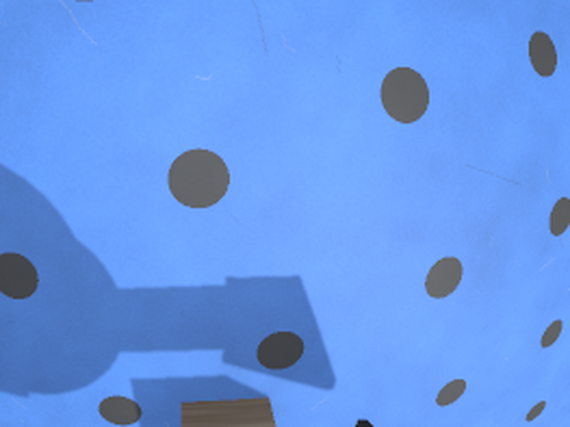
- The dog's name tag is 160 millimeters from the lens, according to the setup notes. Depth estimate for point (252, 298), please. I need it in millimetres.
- 107 millimeters
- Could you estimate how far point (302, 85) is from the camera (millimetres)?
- 93 millimeters
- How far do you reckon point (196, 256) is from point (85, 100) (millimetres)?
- 48 millimeters
